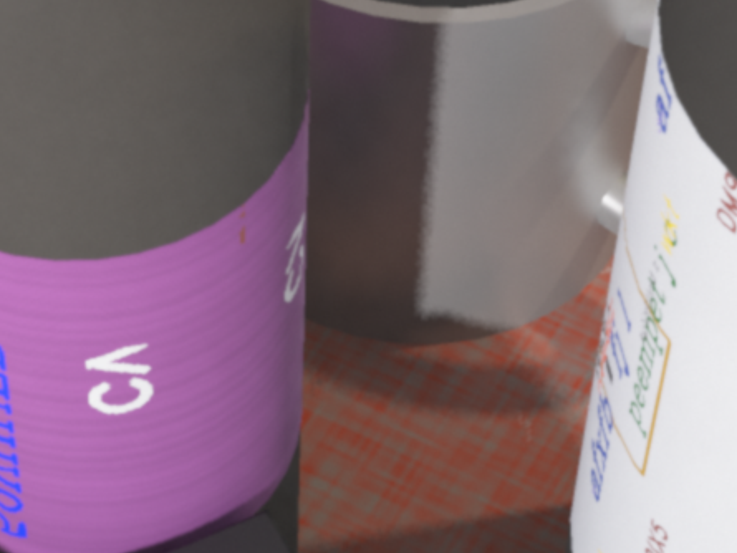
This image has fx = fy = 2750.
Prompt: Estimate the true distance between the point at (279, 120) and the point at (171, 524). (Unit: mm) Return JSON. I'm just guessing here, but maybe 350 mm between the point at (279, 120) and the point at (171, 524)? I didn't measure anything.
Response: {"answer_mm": 76}

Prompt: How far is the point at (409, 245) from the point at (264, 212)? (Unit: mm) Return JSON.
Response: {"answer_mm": 104}

